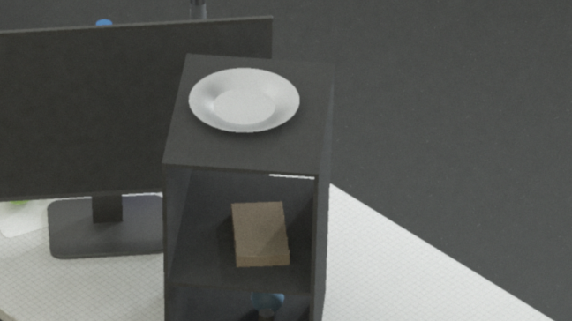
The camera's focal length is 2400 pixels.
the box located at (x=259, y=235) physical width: 0.09 m
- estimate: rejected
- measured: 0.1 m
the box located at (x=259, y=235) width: 0.1 m
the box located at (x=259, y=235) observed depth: 4.52 m
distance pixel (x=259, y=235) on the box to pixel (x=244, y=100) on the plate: 0.27 m
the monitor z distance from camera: 4.85 m
